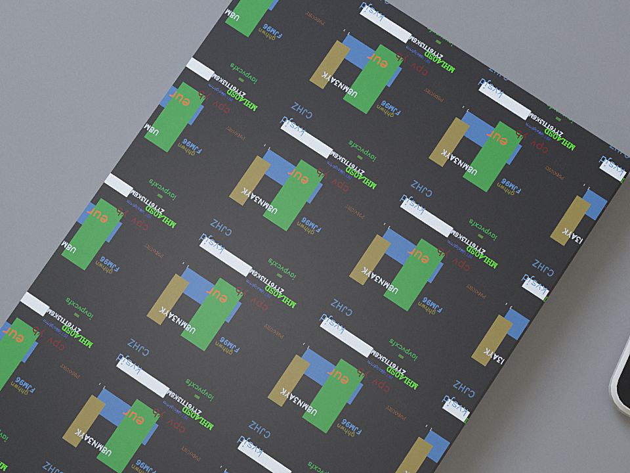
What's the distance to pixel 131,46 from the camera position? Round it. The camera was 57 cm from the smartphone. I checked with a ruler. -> Looks like 67 cm.
